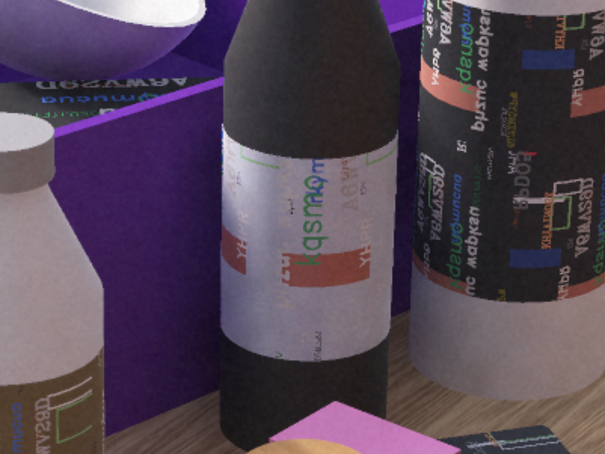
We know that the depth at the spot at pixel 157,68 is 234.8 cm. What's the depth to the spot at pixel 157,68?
234.8 cm
